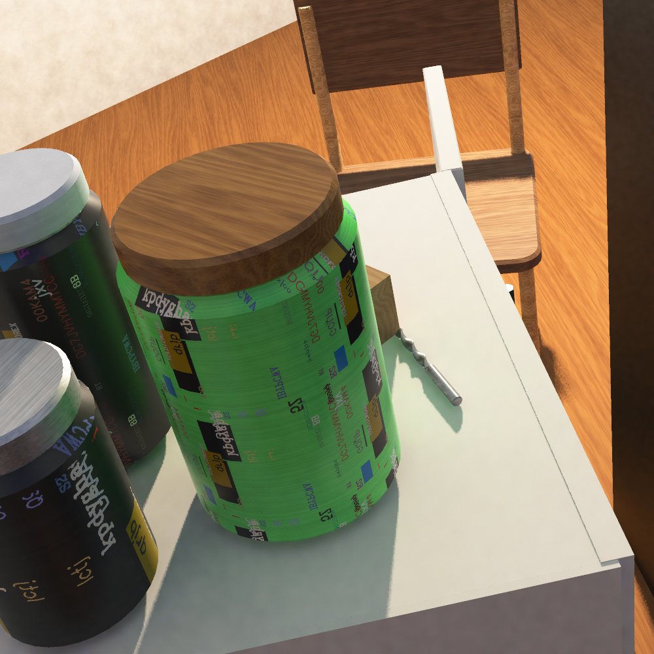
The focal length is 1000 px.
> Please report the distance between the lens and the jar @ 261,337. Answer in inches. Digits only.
13.2
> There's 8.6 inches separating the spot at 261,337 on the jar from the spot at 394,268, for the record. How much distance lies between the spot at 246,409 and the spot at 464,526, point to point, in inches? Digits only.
4.1
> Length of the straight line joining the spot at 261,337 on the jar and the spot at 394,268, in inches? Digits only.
8.6
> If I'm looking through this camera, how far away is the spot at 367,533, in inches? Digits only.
15.7
